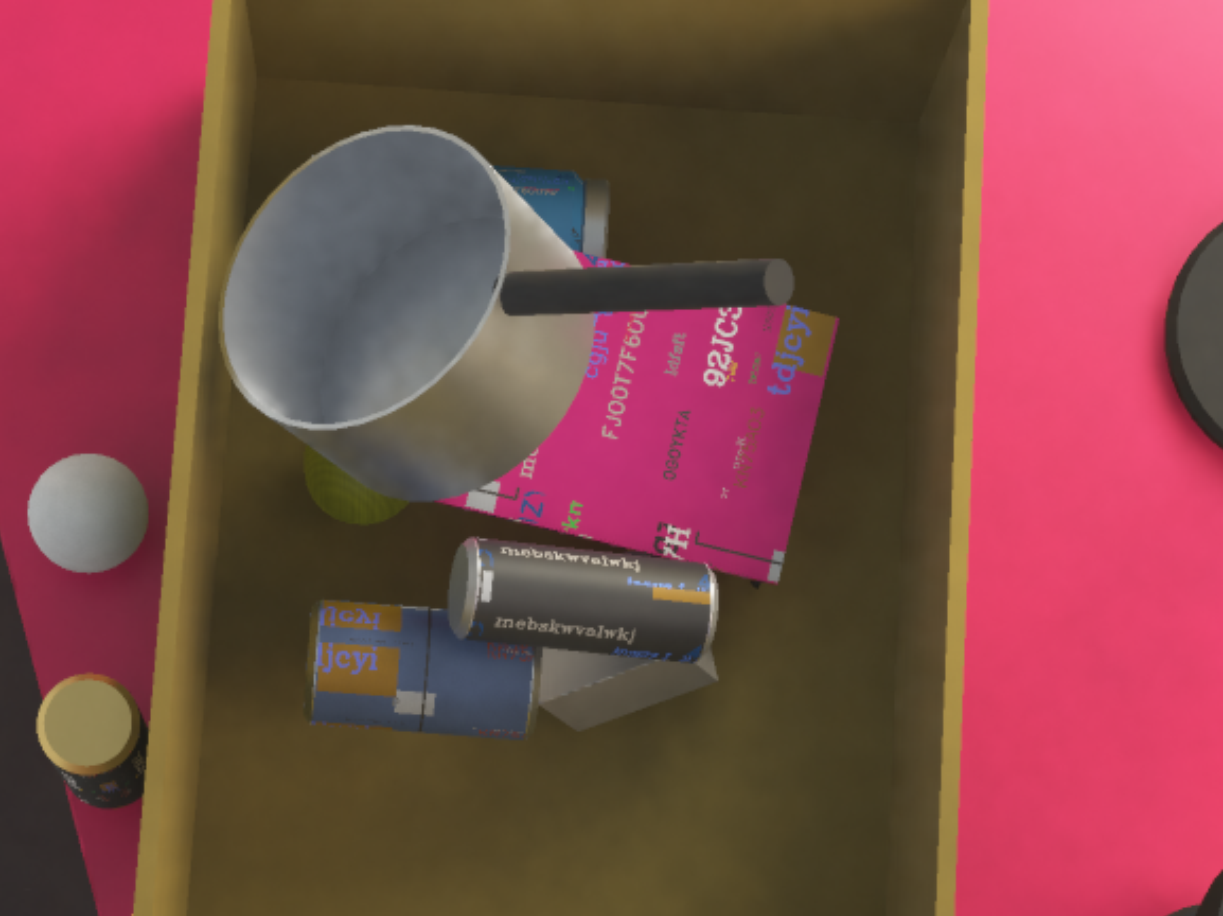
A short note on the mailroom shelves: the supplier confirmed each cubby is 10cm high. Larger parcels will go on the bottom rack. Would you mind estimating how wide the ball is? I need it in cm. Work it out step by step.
Distance ≈ 199.6 cm
Edges: (28, 513), (147, 513)
Apparent span = 147 − 28 = 119 px
Focal length ≈ 3670 px
Physical span = distance × apparent span / focal length = 199.6 × 119 / 3670 = 6.5 cm
